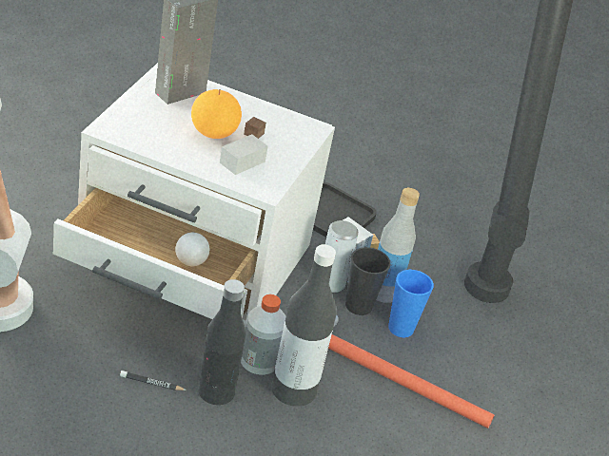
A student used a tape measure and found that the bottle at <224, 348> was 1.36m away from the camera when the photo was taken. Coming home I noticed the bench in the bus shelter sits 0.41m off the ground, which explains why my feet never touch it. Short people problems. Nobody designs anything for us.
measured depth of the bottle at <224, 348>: 1.36m
